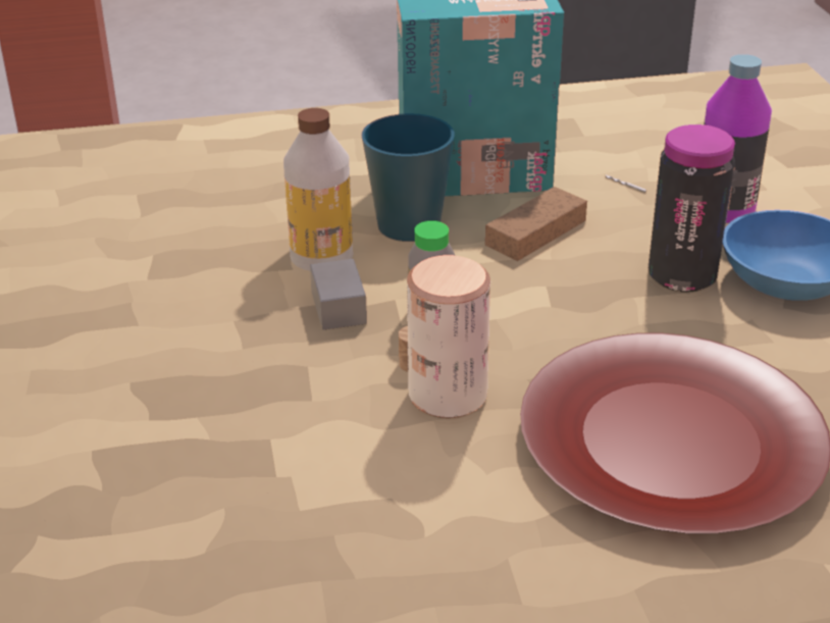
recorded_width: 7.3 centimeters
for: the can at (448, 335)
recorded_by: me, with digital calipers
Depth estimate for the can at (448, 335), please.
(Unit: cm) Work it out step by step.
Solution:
Physical size ~ 7.3 cm (your figure)
Endpoints: (408, 336), (488, 336)
Size in pixels = 488 - 408 = 80 px
Focal length ~ 1240 px
Depth = focal length * physical size / size in pixels = 1240 * 7.3 / 80 = 113.2 cm
